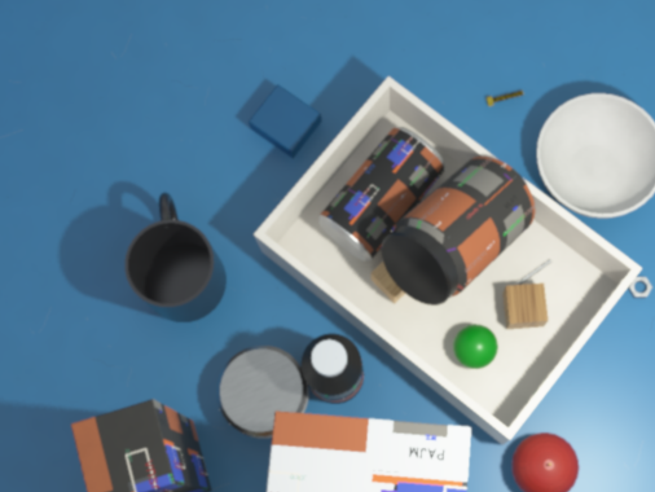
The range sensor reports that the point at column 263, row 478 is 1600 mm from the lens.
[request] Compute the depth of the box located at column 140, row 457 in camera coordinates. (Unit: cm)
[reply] Depth: 133.5cm.
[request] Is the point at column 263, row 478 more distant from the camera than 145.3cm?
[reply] yes
